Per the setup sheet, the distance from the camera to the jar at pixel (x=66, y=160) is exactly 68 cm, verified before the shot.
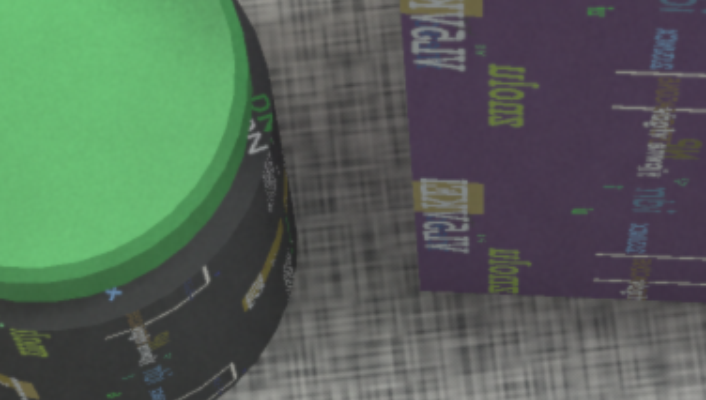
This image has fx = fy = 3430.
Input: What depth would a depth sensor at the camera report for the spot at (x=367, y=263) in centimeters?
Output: around 80.5 cm
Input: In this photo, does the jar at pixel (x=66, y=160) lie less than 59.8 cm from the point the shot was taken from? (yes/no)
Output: no
